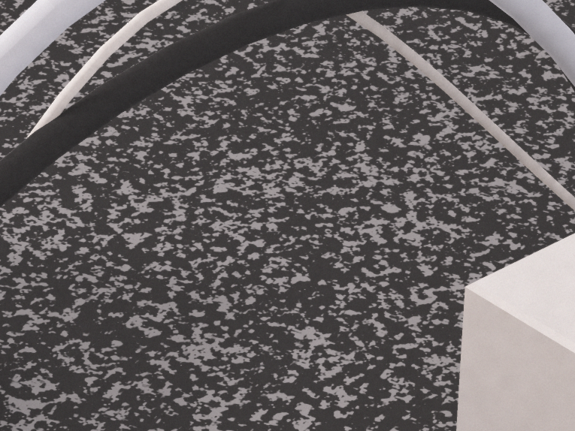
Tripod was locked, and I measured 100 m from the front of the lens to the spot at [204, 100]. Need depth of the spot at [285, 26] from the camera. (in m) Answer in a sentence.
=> Its depth is about 0.787 m.
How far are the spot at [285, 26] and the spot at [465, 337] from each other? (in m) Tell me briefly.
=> roughly 0.257 m
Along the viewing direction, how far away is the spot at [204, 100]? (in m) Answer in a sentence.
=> That 100 m doesn't fit this picture. I'd estimate 1.257 m.
